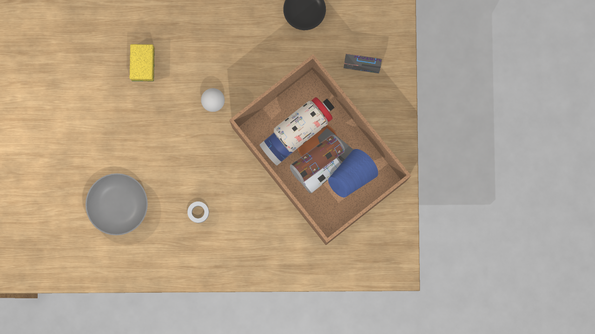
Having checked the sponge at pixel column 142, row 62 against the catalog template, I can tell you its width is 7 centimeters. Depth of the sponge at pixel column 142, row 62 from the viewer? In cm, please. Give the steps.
True span = 7.0 cm, as given
Edge pixels: (129, 62), (154, 62)
Span in the image = 154 - 129 = 25 px
Focal length ~ 1450 px
Depth = focal length * true span / span in the image = 1450 * 7.0 / 25 = 406.0 cm
